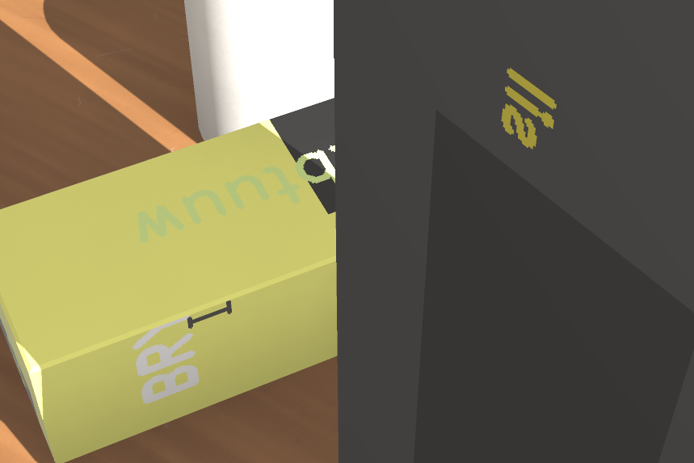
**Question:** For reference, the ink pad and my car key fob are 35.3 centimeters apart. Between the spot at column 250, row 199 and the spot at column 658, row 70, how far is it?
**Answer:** about 19 centimeters

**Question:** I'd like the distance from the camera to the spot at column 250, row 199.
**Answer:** about 33.5 centimeters

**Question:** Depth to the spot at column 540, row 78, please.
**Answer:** about 17.2 centimeters

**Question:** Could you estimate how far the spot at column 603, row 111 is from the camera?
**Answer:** about 16.6 centimeters

